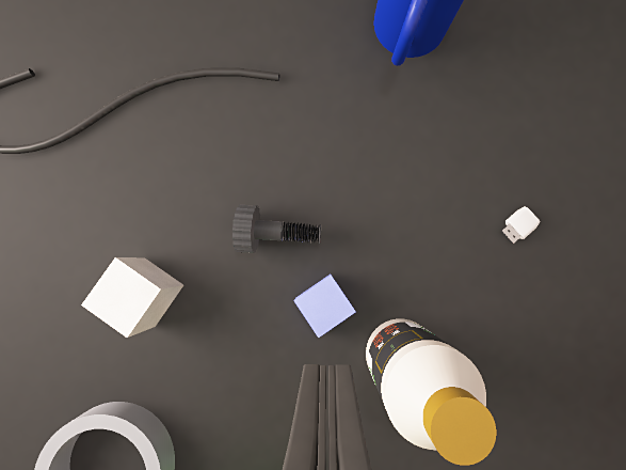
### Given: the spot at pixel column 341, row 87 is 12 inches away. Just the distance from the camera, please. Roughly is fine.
12 inches

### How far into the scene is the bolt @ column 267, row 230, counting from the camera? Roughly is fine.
About 11 inches

